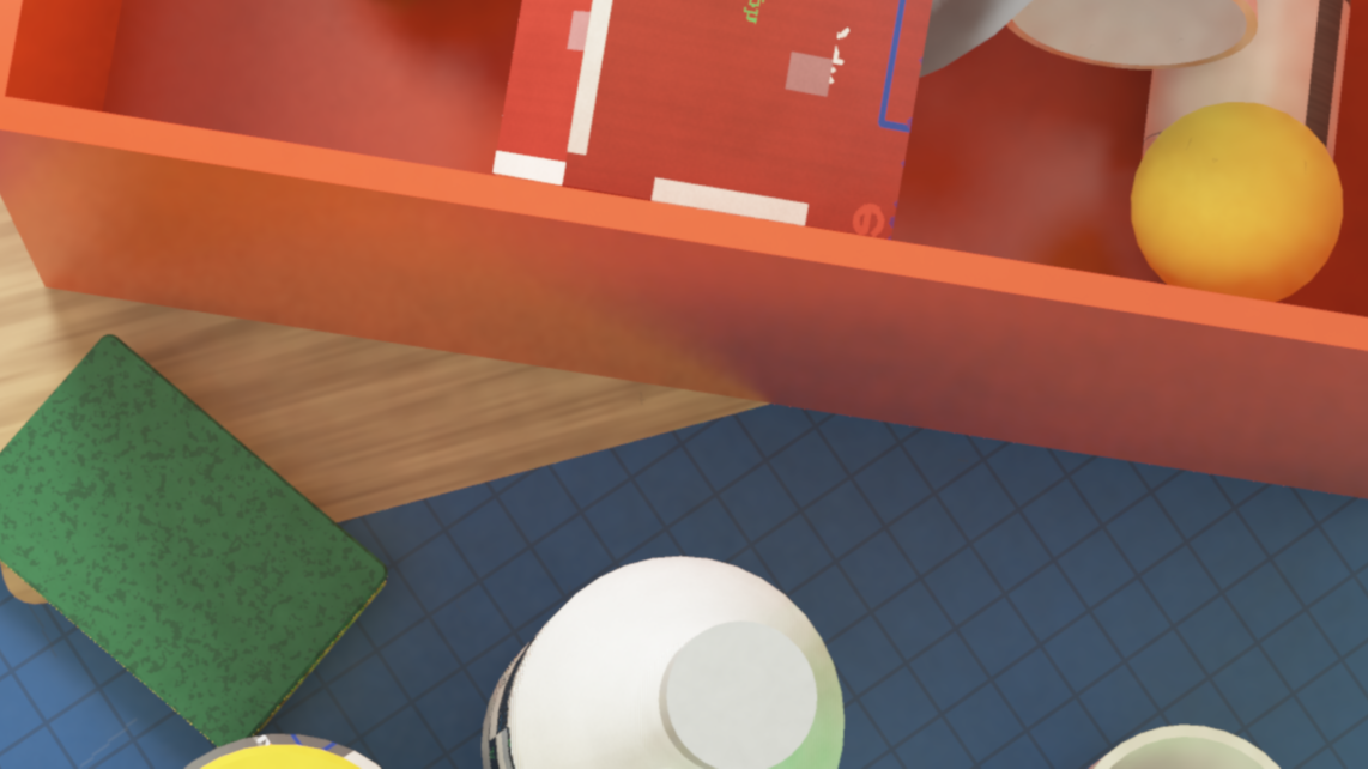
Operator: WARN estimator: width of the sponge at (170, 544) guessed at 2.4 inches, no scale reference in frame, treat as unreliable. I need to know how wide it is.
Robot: 2.7 inches
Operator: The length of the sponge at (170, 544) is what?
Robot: 4.2 inches
